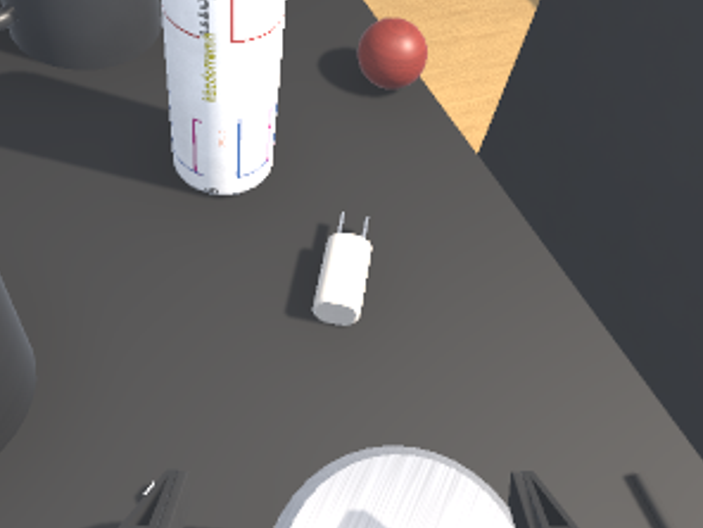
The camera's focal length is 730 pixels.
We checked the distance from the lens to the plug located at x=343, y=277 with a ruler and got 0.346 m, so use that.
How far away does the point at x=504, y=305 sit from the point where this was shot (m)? 0.377 m
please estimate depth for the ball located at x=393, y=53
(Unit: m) 0.422 m
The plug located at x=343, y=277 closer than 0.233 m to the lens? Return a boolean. false
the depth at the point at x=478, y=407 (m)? 0.342 m
